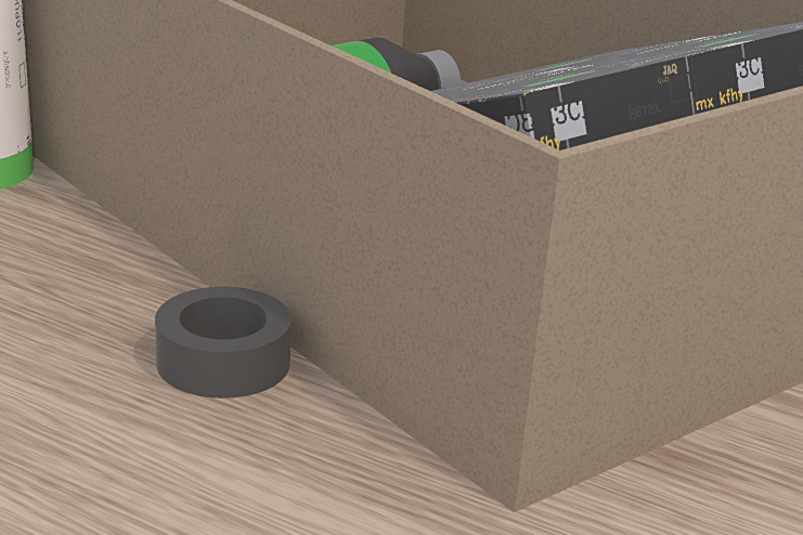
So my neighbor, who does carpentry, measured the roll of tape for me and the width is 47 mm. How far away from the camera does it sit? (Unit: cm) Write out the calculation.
Physical size = 4.7 cm (as stated)
Edges: (156, 342), (289, 342)
Apparent size = 289 - 156 = 133 px
Focal length: about 1370 px
Depth = focal length * physical size / apparent size = 1370 * 4.7 / 133 = 48.4 cm
